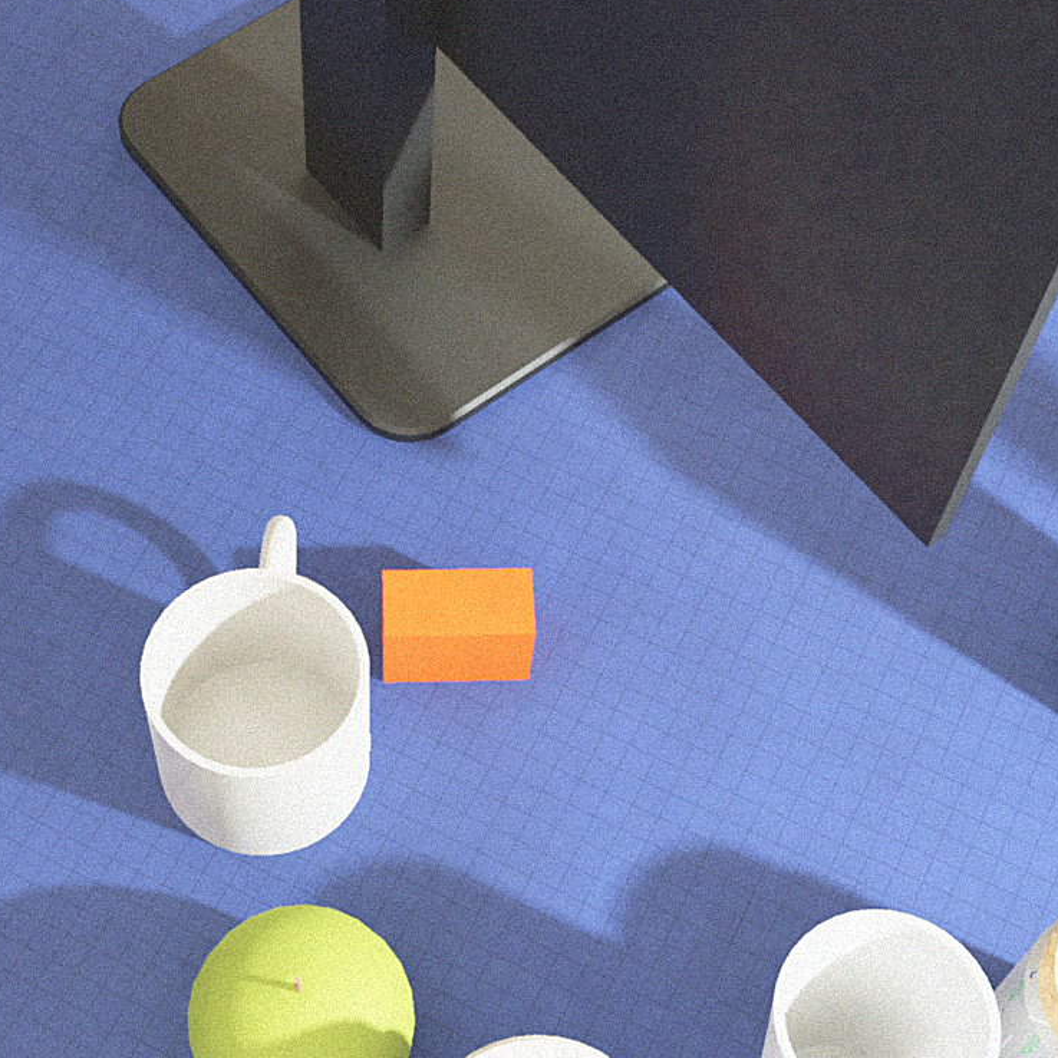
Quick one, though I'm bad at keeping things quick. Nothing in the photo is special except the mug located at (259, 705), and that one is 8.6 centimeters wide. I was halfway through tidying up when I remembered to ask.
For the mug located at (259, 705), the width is 8.6 centimeters.
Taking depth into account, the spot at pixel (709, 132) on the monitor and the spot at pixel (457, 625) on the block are 21 centimeters apart.
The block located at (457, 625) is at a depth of 83.1 centimeters.
